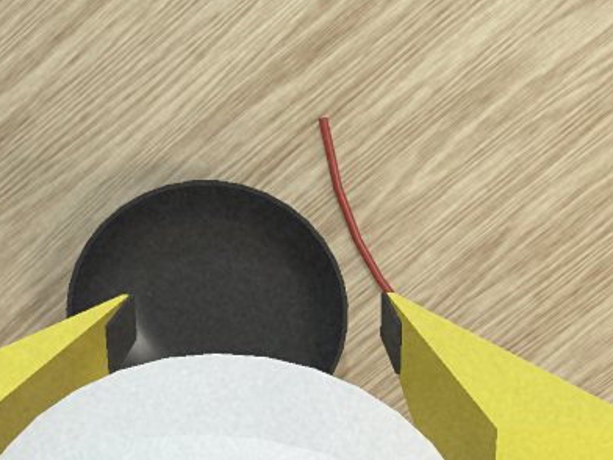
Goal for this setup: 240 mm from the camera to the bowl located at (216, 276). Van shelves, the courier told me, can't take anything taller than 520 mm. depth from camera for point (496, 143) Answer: approx. 333 mm
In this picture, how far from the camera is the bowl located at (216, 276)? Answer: approx. 338 mm
